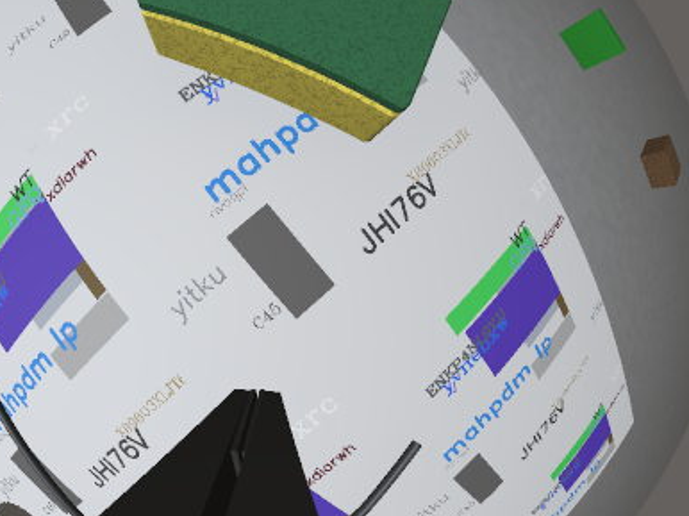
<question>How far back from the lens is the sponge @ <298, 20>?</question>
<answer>approx. 8 cm</answer>
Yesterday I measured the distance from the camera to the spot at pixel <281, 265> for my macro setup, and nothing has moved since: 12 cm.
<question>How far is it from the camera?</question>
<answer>12 cm</answer>
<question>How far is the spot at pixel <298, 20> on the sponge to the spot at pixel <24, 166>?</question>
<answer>approx. 12.1 cm</answer>
